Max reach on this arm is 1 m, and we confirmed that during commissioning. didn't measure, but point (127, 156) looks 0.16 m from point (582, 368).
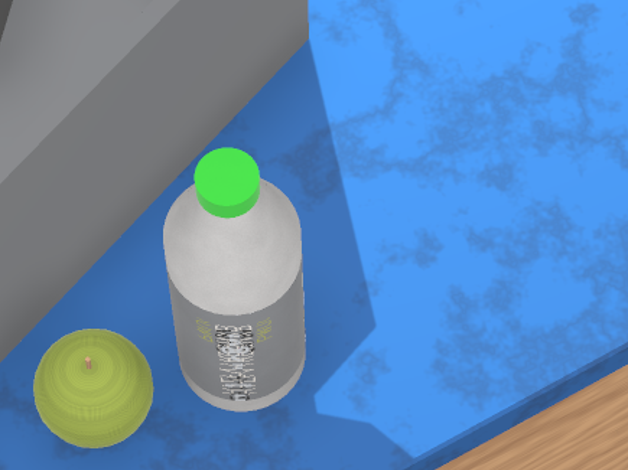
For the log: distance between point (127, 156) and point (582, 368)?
Approximately 0.26 m.
